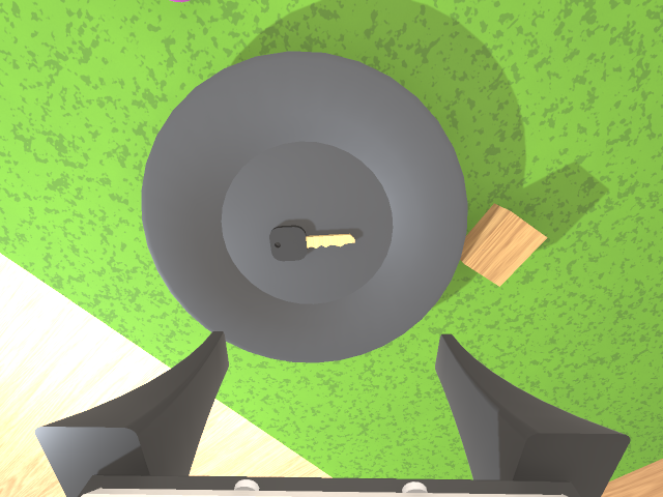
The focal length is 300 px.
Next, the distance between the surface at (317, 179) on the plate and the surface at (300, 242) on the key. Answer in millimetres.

43

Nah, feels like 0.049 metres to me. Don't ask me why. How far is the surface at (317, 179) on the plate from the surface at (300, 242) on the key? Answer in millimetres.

43

